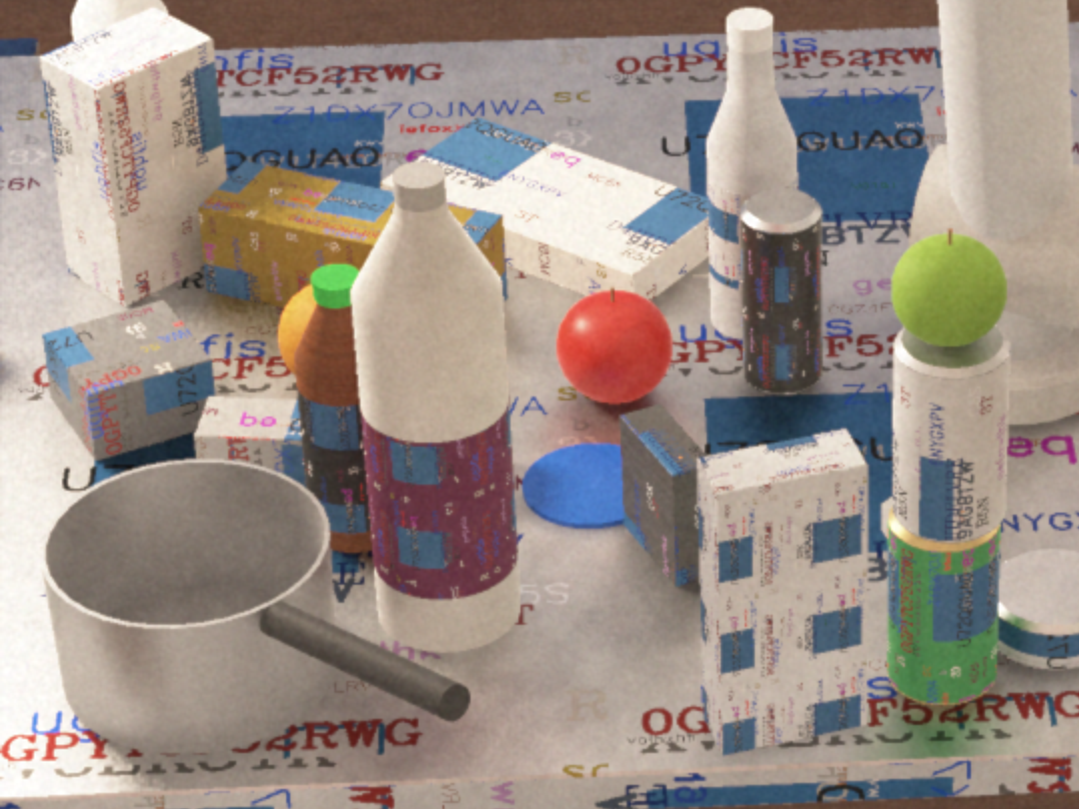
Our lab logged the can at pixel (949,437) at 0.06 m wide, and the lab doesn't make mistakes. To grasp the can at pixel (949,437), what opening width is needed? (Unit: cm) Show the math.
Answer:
Actual size ~ 6.0 cm (as stated)
No estimate is needed, so the answer is 6.0 cm.
